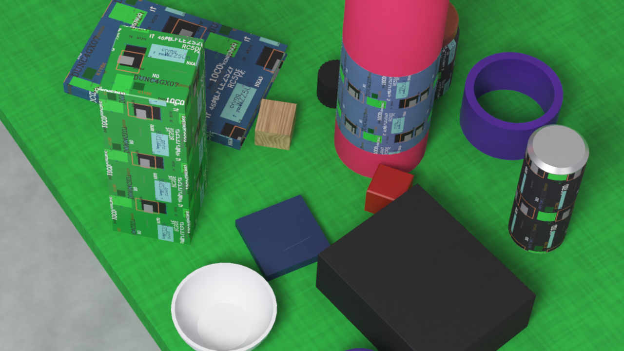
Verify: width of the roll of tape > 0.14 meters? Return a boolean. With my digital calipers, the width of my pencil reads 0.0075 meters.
false
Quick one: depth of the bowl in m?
roughly 1.51 meters
